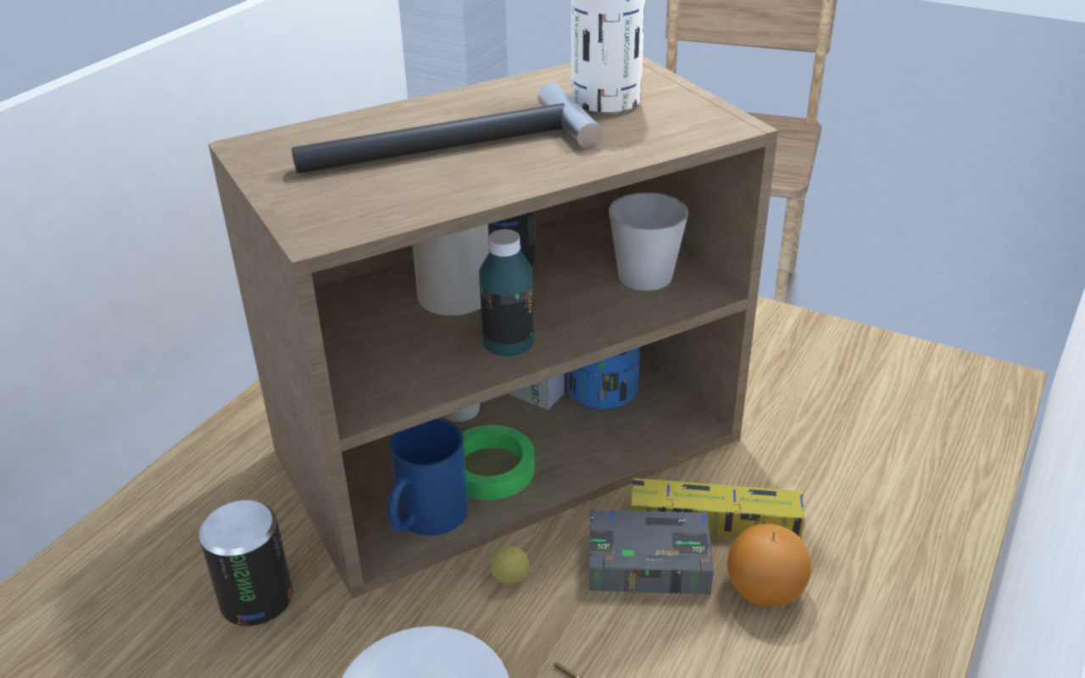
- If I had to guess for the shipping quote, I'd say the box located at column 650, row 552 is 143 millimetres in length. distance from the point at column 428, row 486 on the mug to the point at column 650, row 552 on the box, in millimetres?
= 240
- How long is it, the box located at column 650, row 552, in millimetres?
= 124
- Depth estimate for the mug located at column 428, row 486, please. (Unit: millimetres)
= 1090
